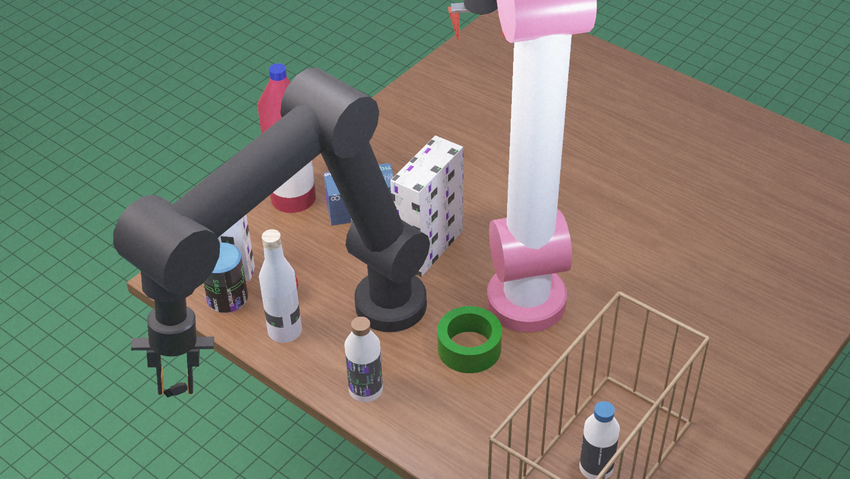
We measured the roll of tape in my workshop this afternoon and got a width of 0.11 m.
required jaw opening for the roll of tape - 0.11 m.
